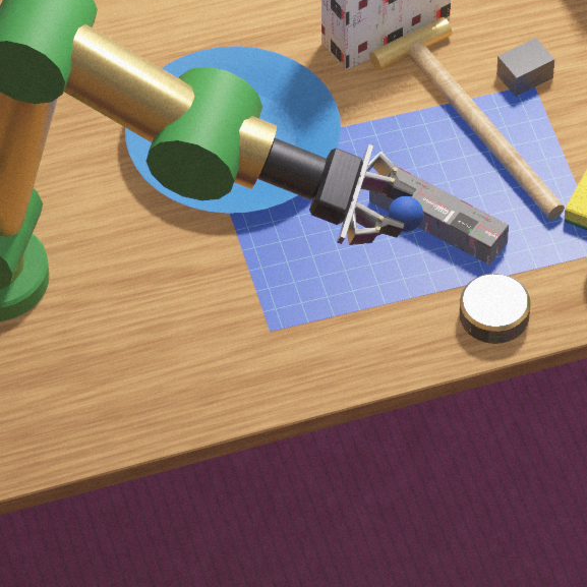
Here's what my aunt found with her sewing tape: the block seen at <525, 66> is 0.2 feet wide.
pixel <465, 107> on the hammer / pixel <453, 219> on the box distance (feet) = 0.6
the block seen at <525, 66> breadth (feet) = 0.2
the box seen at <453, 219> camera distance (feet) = 11.3
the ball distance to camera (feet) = 10.3
